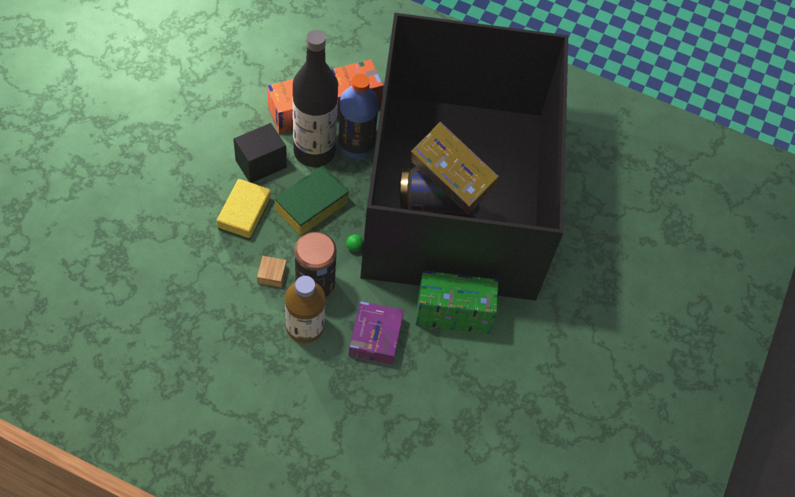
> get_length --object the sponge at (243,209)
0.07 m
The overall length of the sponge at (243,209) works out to 0.07 m.
